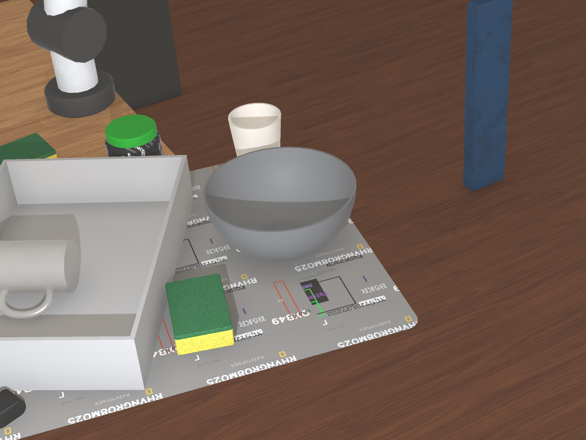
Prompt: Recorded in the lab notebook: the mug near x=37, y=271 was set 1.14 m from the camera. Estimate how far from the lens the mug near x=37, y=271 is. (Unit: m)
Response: 1.14 m

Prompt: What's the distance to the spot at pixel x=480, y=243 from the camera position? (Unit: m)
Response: roughly 2.41 m

